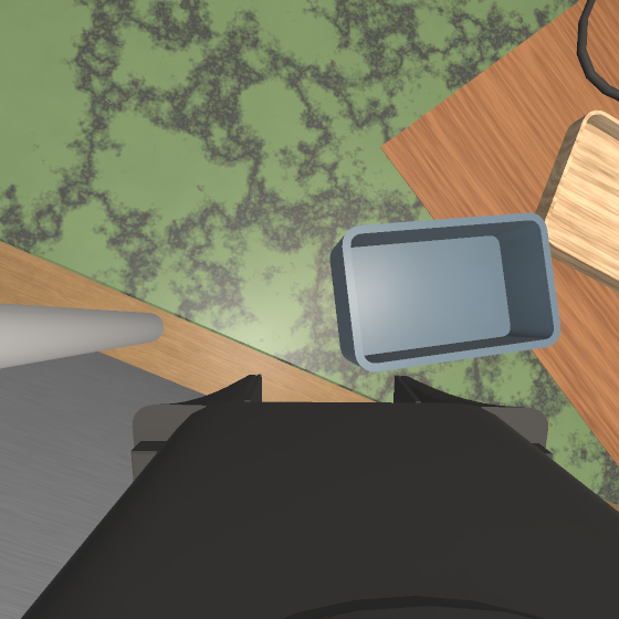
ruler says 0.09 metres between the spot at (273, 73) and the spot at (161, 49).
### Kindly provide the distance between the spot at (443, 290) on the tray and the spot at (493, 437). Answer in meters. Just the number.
0.21

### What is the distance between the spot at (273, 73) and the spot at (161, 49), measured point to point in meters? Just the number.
0.09

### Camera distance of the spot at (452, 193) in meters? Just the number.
0.26

